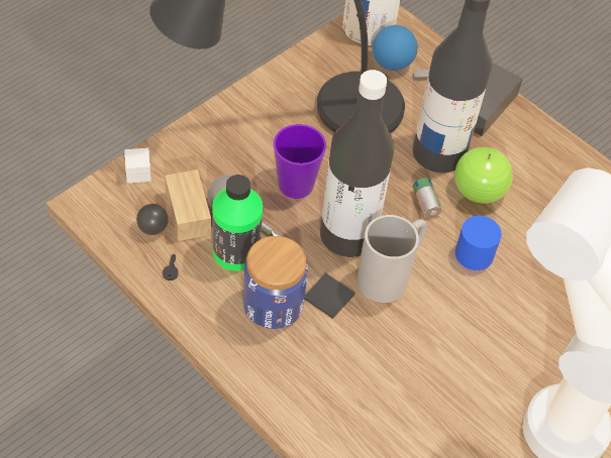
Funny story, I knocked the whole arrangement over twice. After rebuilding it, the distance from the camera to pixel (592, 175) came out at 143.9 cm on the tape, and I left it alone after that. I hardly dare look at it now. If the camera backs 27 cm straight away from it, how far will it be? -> 170.9 cm.
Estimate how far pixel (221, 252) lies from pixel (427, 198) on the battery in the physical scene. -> ~37.3 cm.
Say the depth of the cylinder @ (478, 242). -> ~190.7 cm.
